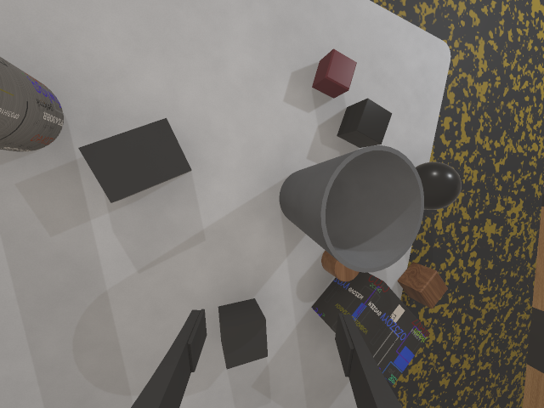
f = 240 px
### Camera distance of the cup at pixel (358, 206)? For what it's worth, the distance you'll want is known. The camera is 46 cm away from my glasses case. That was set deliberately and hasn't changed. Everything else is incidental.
22 cm.

